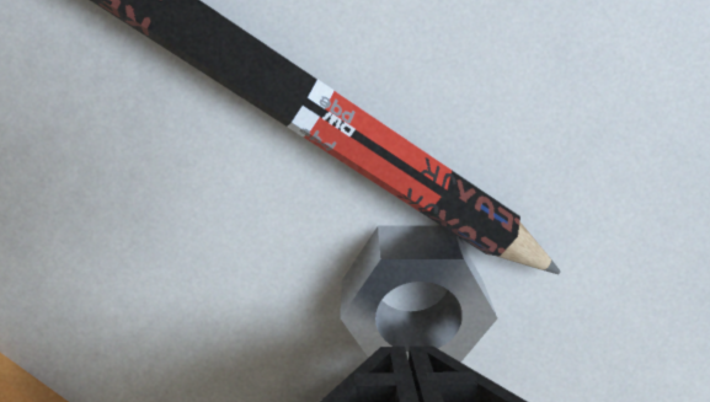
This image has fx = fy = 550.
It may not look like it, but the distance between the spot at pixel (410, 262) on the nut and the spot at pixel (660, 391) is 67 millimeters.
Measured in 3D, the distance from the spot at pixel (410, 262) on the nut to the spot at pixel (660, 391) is 67 millimeters.
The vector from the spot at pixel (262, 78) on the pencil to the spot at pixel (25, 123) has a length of 43 millimeters.
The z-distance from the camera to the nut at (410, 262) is 86 millimeters.
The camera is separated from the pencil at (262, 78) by 78 millimeters.
